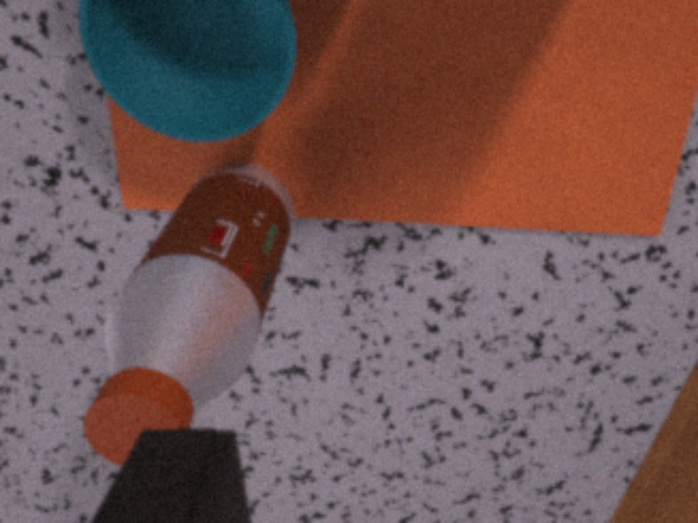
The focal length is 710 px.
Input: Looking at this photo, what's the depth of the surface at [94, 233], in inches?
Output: 14.8 inches
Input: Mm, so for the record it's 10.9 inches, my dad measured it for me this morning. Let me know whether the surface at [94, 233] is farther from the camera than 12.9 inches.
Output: no
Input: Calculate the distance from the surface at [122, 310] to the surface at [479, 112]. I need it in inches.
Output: 5.3 inches
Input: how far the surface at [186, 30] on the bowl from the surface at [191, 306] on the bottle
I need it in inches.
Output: 4 inches
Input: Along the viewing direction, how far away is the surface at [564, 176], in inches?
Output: 9.8 inches
